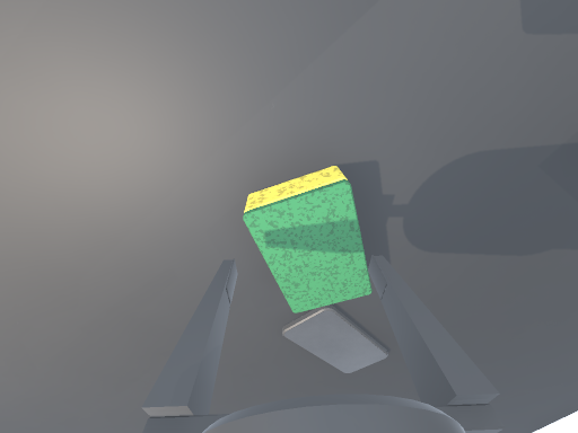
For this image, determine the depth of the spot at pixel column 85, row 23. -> 0.112m
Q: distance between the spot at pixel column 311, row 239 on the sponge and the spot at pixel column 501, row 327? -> 0.326m
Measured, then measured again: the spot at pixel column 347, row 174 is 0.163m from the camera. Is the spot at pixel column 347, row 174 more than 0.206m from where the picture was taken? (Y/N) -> N
